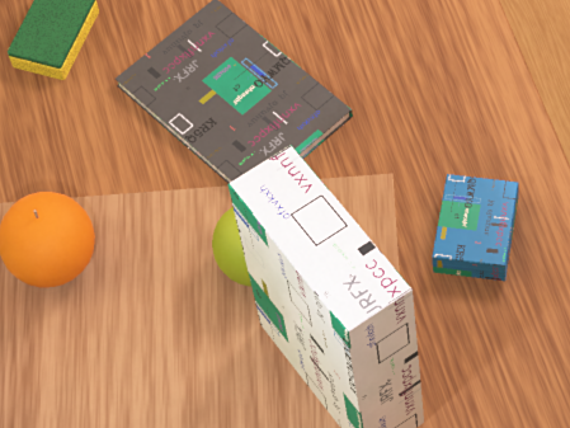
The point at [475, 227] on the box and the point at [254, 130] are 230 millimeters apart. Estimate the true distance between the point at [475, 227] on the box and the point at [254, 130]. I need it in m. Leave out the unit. 0.23
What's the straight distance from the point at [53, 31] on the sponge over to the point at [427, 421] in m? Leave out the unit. 0.52
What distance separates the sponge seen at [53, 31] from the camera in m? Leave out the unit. 1.85
